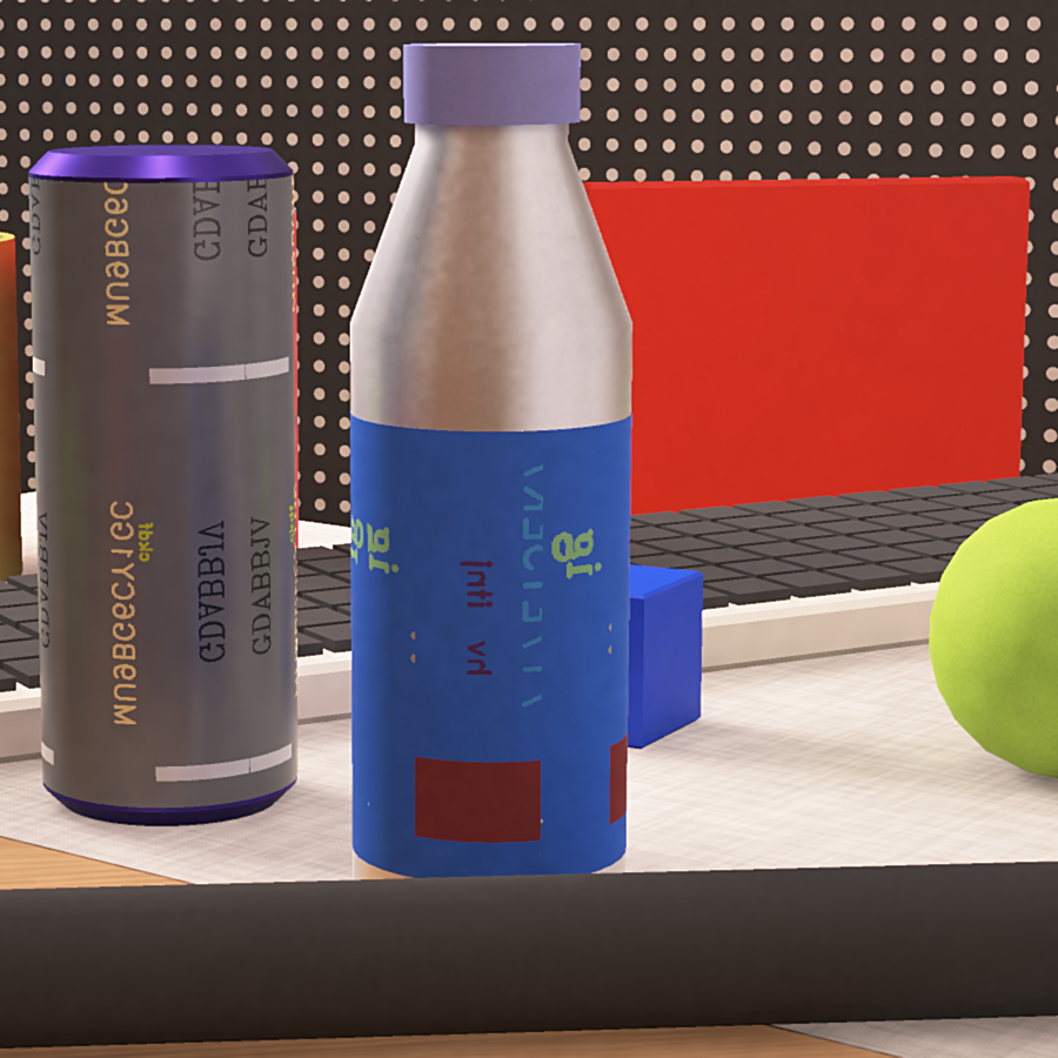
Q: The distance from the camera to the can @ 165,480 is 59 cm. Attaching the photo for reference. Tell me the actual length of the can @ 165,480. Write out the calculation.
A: Depth ≈ 59.0 cm (as stated)
Opposite edges: (160, 145), (167, 825)
Span in pixels = √((167 - 160)² + (825 - 145)²) = 680 px
Focal length ≈ 2970 px
True span = depth · span in pixels / focal length = 59.0 · 680 / 2970 = 13.5 cm
